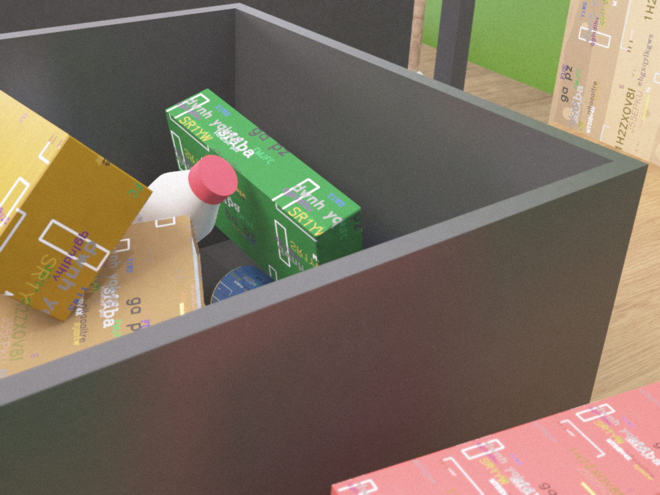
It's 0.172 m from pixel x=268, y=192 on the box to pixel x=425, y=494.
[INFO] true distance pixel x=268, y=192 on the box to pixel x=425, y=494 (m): 0.172
